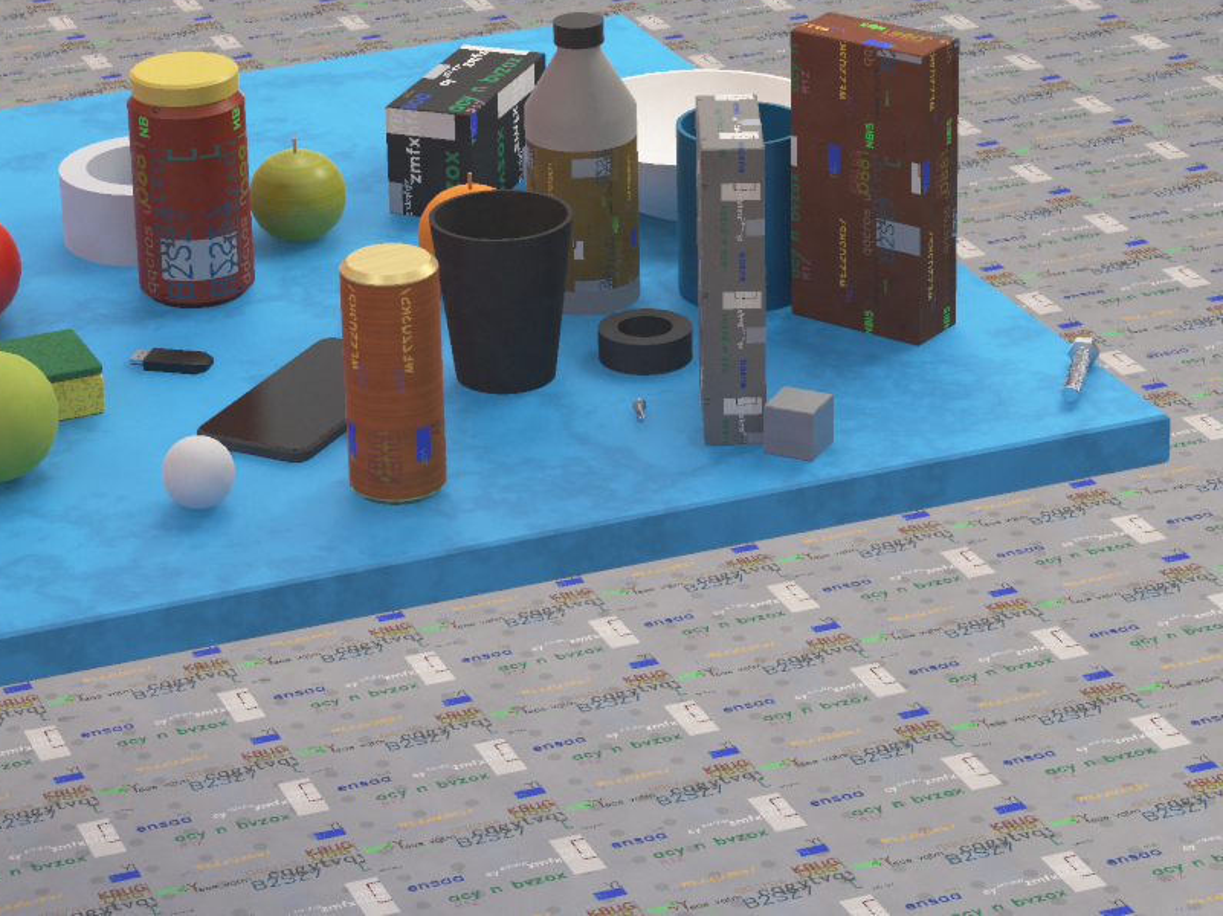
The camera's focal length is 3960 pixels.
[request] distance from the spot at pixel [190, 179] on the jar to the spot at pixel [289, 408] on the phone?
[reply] They're about 0.19 metres apart.
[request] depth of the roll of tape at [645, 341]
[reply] Somewhere near 2.28 metres.
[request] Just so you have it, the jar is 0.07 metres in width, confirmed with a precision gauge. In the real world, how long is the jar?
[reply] 0.16 metres end to end.
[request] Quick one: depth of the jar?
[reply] 2.41 metres.
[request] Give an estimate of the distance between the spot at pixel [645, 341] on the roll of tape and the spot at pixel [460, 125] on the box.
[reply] I get 0.28 metres.
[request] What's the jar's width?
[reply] That's given as 0.07 metres.
